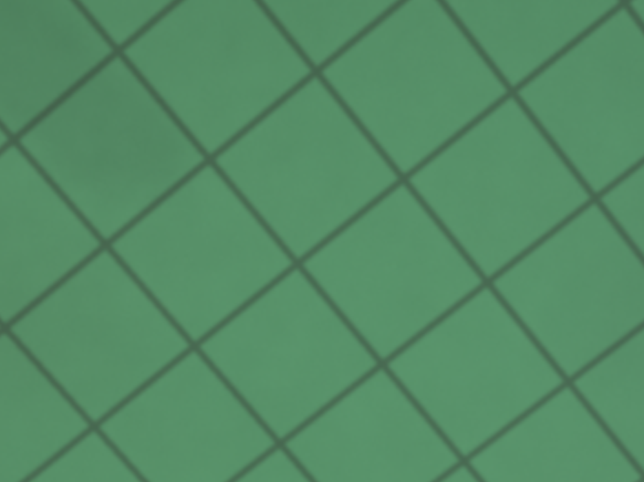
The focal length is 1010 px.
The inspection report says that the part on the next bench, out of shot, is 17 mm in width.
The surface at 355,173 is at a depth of 157 mm.
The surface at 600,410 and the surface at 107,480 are 81 mm apart.
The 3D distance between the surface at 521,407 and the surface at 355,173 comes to 47 mm.
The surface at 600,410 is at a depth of 164 mm.
